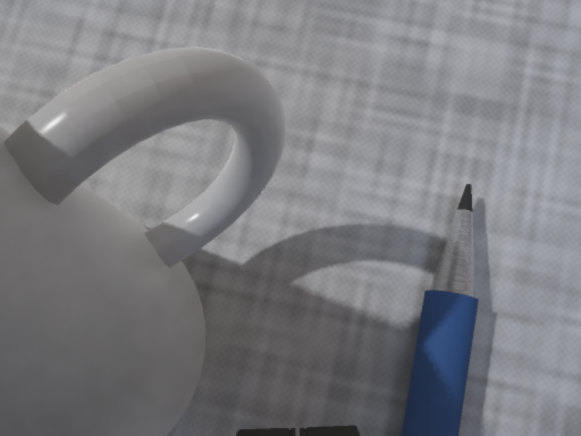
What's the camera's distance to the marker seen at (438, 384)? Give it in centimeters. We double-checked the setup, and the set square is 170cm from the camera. I'd say 12.6cm.
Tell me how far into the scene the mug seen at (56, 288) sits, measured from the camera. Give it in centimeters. Roughly 6.5cm.
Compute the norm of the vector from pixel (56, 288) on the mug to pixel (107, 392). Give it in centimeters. roughly 2.4cm
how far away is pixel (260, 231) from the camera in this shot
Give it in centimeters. 15.1cm from the camera.
